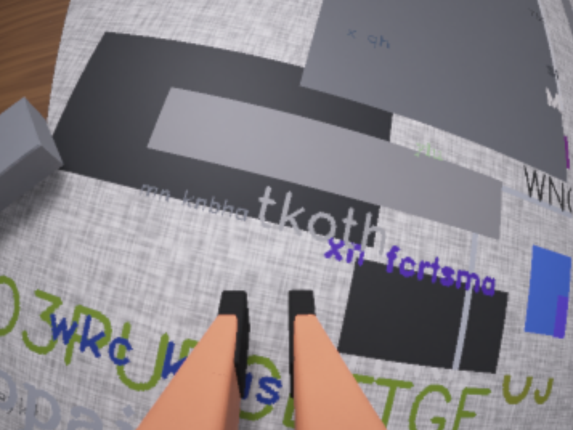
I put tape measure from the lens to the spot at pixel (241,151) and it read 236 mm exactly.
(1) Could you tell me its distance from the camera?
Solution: 236 mm
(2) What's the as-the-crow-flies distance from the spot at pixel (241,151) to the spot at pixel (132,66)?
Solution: 110 mm
